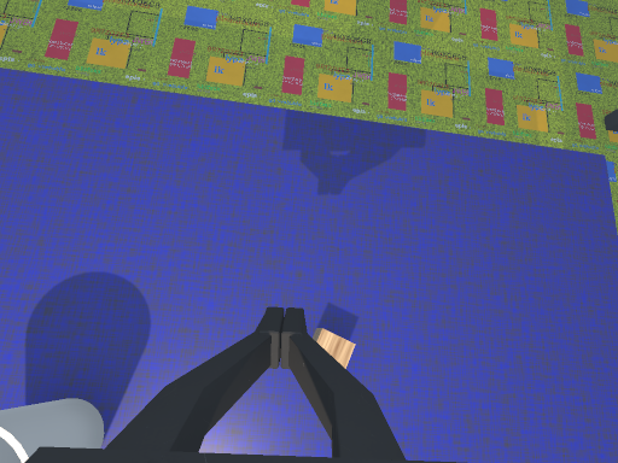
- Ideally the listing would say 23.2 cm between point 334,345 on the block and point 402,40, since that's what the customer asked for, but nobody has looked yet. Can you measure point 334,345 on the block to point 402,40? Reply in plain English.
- Just about 119 cm.
